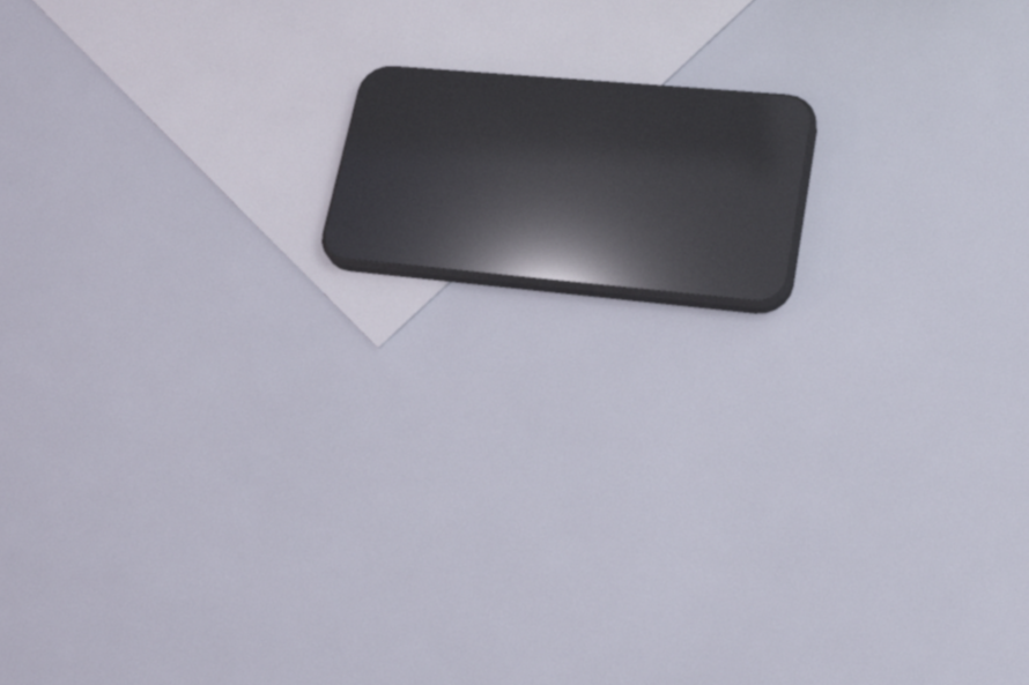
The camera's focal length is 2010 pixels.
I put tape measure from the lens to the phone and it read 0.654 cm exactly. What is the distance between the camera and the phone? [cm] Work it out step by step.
0.654 cm can't be right, so I'll go by the picture.
Real size ≈ 15.5 cm
Endpoints: (341, 159), (805, 207)
Size in pixels = √((805 − 341)² + (207 − 159)²) = 466 px
Distance from the camera = focal length × real size ÷ size in pixels = 2010 × 15.5 ÷ 466 = 66.9 cm
